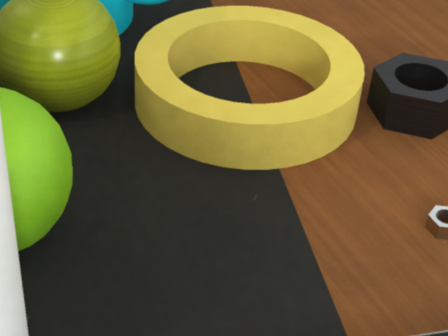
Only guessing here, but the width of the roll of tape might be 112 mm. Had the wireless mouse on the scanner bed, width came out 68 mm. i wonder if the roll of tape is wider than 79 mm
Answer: Yes.
